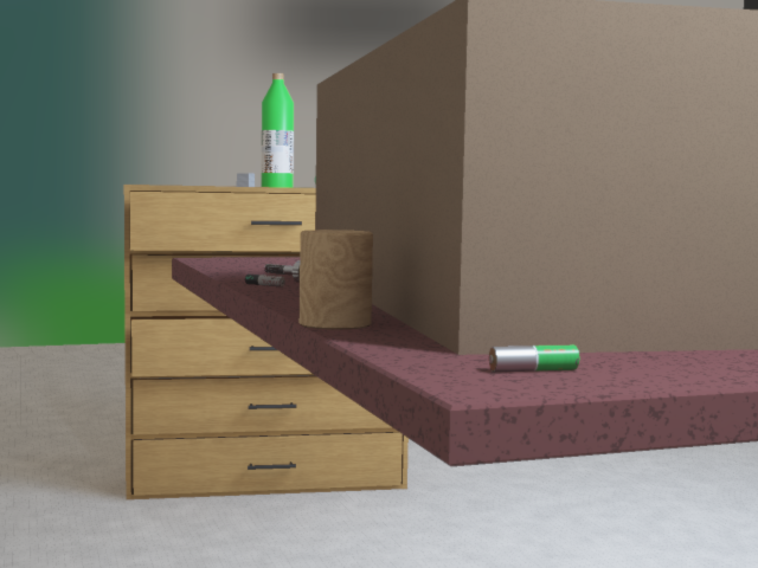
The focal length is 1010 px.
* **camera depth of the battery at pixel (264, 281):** 1011 millimetres
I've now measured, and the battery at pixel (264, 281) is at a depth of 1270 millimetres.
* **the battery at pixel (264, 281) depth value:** 1270 millimetres
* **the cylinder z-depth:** 901 millimetres
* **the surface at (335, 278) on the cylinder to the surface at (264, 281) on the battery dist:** 384 millimetres
